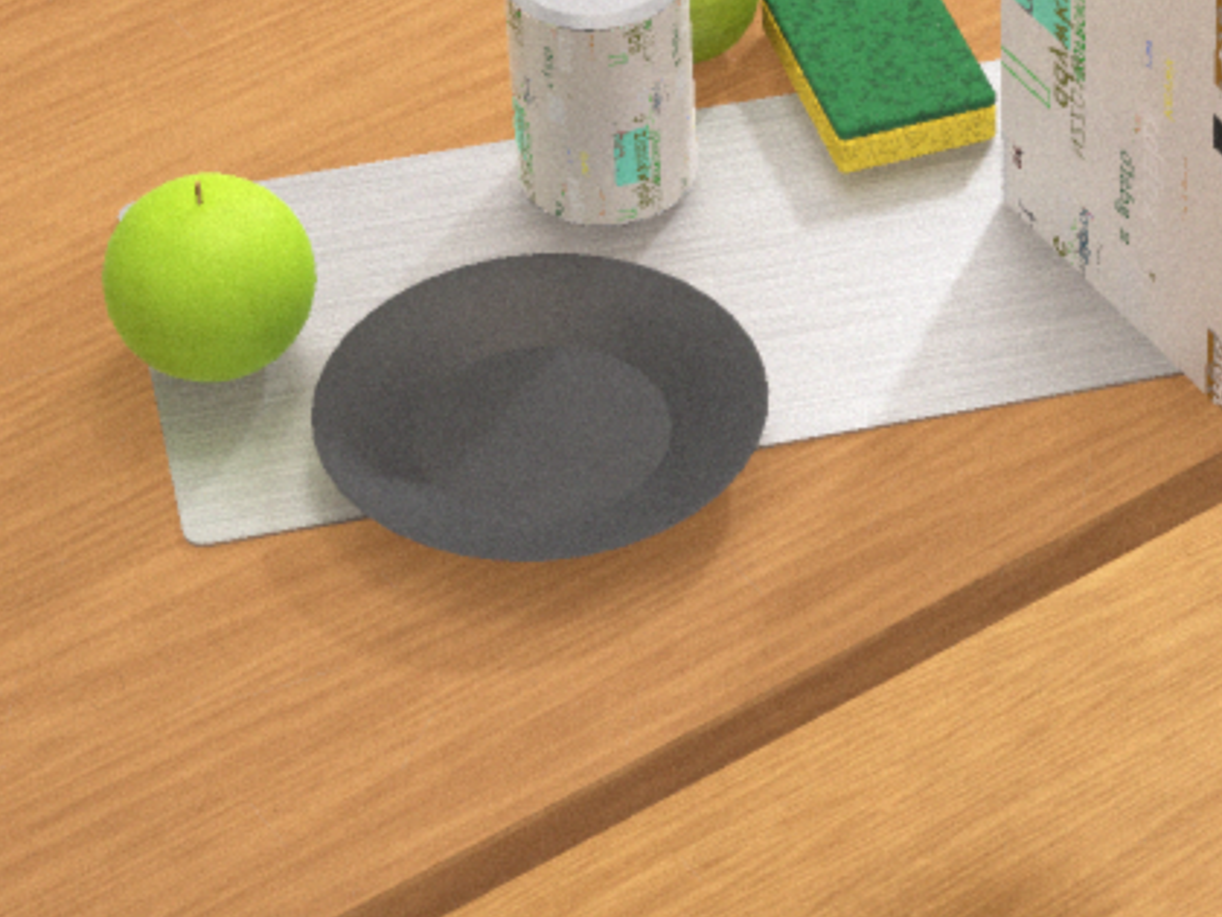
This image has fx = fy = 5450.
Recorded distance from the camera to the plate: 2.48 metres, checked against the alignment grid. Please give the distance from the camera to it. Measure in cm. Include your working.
Depth = 248.0 cm (given)
There's nothing to calculate: the depth is 248.0 cm.
